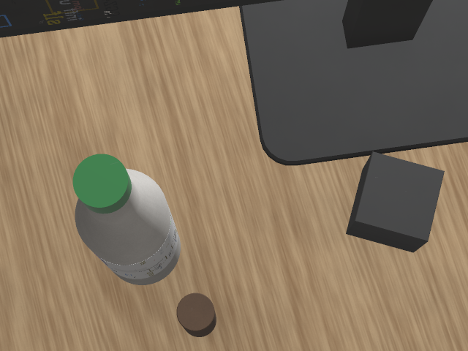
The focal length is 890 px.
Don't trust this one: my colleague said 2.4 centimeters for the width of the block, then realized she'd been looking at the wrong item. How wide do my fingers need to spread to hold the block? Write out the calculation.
Distance ≈ 66.7 cm
Edge pixels: (357, 192), (433, 213)
Span in pixels = √((433 - 357)² + (213 - 192)²) = 79 px
True span = distance · span in pixels / focal length = 66.7 · 79 / 890 = 5.9 cm
